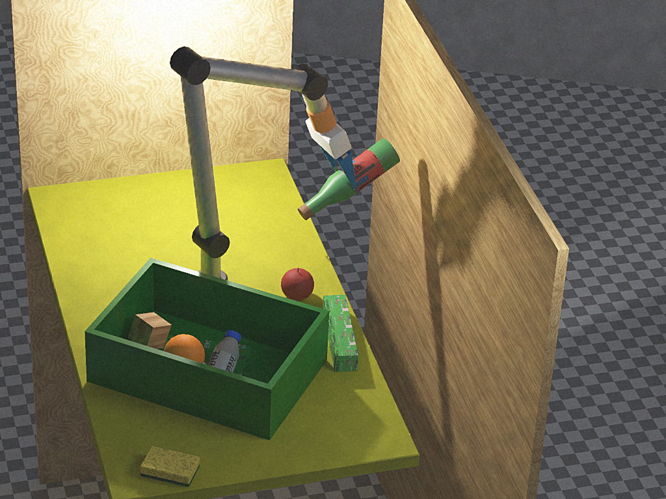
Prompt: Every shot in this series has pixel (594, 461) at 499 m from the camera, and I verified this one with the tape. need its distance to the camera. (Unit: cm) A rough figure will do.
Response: About 499 centimeters, going by the photo. Is 499 m a typo?

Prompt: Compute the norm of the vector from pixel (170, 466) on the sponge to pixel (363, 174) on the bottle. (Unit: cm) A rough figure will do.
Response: 84 centimeters.

